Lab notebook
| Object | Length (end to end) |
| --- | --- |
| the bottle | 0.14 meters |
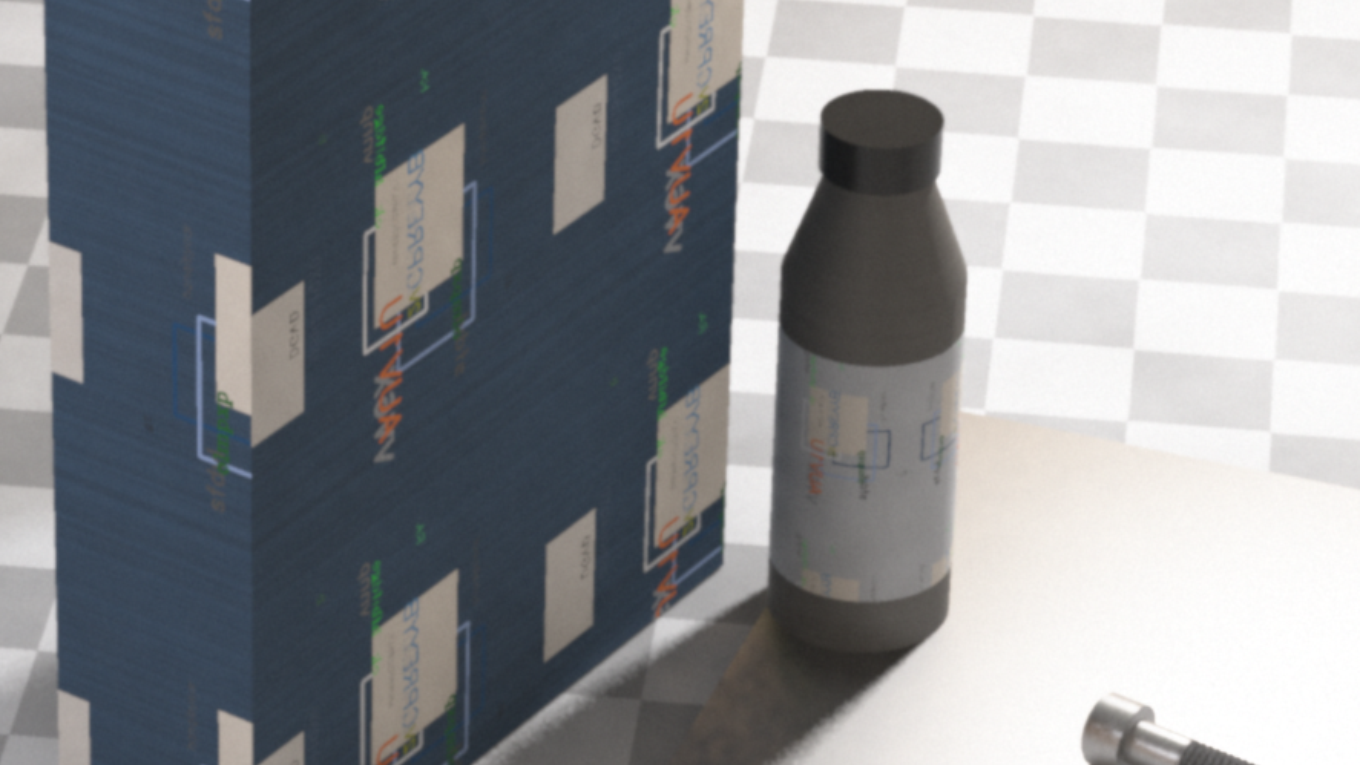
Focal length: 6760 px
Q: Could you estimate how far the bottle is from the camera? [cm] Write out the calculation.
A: True span ≈ 14.0 cm (your figure)
Edge pixels: (855, 652), (883, 90)
Apparent span = sqrt((883 - 855)^2 + (652 - 90)^2) = 563 px
Depth = focal length * true span / apparent span = 6760 * 14.0 / 563 = 168.1 cm
